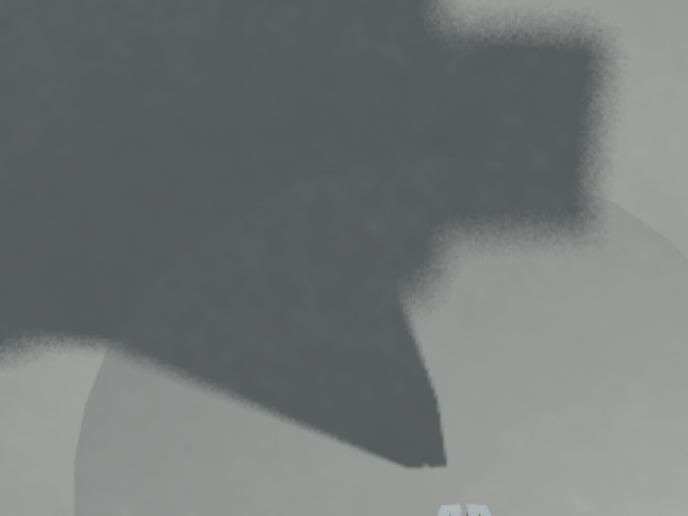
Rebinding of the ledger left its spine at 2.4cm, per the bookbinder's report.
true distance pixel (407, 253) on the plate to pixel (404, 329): 1.3cm.
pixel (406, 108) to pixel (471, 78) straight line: 1.1cm.
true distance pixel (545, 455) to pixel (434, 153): 5.8cm.
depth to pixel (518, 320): 13.6cm.
